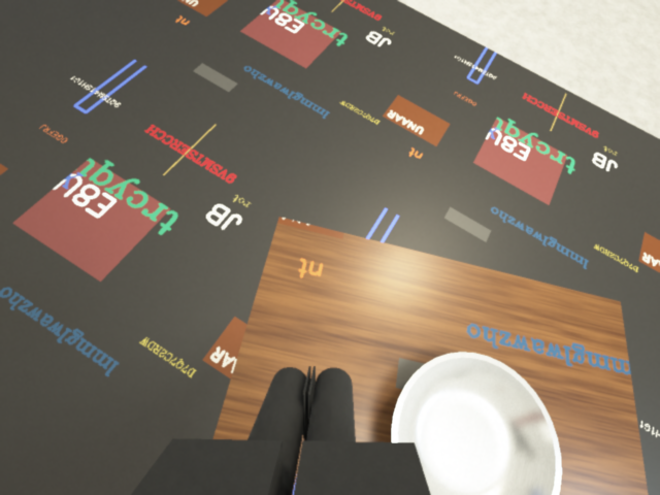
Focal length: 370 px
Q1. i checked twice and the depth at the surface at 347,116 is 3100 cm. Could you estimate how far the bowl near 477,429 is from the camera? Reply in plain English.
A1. About 21.6 cm from the camera.

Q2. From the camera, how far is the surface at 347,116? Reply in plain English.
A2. It looks closer to 30.4 cm, so I'd double-check that 3100 cm.

